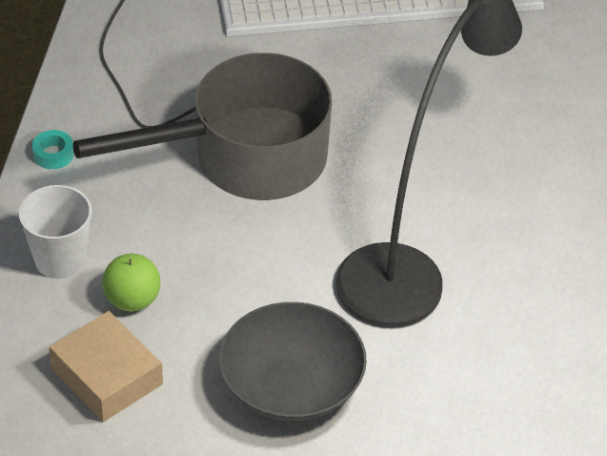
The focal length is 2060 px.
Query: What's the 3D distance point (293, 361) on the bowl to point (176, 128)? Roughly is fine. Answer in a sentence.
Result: The 3D distance between point (293, 361) on the bowl and point (176, 128) comes to 1 ft.
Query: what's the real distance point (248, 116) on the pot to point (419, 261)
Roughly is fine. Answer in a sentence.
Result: The Euclidean distance from point (248, 116) on the pot to point (419, 261) measures 1 ft.
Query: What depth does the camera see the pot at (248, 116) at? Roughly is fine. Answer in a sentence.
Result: The pot at (248, 116) has a depth from the camera of 9 ft.
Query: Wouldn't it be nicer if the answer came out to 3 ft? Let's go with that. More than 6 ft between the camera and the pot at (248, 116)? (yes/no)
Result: yes
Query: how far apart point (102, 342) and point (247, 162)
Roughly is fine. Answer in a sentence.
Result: The segment joining point (102, 342) and point (247, 162) has a length of 1 ft.
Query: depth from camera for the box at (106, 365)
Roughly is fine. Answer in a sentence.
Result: The box at (106, 365) sits 8 ft from the camera.
